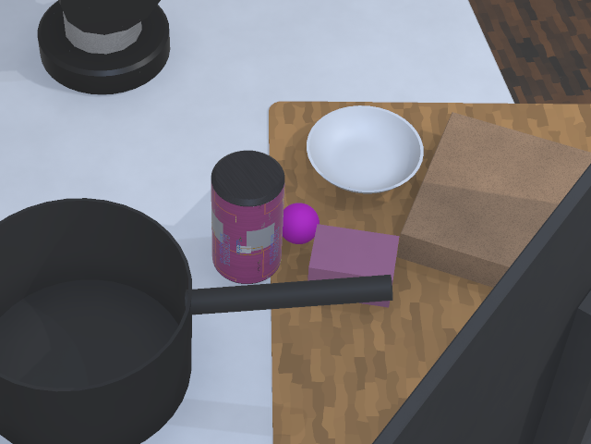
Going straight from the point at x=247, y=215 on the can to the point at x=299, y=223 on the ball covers 4 inches.
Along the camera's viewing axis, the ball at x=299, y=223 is 51 inches out.
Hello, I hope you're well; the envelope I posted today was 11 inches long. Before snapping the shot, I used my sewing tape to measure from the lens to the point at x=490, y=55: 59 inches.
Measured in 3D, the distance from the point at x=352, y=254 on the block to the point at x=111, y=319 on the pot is 9 inches.
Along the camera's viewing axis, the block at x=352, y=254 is 50 inches out.
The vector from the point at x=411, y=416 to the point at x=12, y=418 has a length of 22 inches.
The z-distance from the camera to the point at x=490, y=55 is 59 inches.
